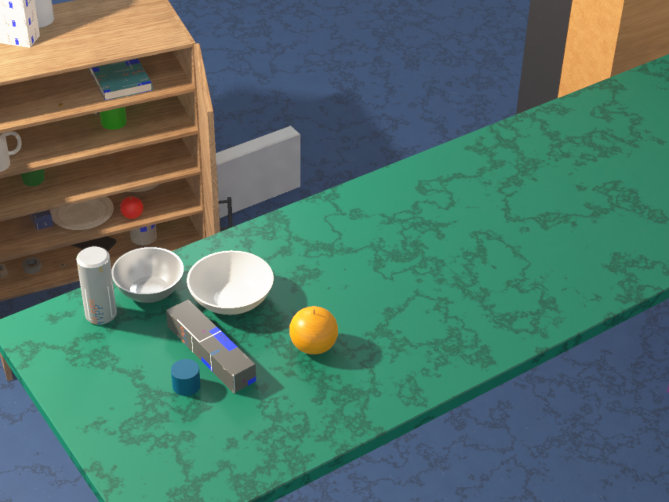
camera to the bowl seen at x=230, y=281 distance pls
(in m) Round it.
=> Its depth is about 2.2 meters.
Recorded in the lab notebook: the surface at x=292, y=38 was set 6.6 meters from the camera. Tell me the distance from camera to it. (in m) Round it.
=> That's 6.6 meters.
